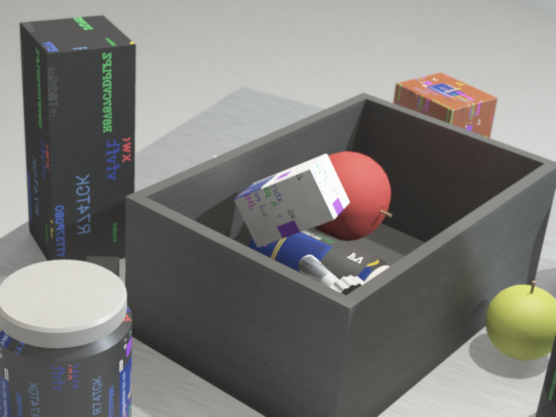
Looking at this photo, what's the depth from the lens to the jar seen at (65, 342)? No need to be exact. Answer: ~62 centimeters.
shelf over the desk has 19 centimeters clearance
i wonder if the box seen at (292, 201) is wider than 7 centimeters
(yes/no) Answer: No.
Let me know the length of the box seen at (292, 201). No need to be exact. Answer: ~8 centimeters.
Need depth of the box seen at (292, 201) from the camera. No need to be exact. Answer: ~78 centimeters.
